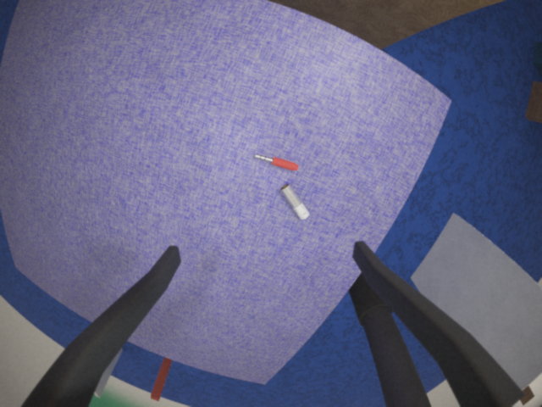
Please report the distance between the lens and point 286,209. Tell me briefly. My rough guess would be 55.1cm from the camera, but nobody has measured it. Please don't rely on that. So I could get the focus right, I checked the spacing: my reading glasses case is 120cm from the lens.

Point 286,209 sits 41.6cm from the camera.

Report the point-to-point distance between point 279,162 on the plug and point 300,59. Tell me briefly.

Measured in 3D, the distance from point 279,162 on the plug to point 300,59 is 16.8cm.

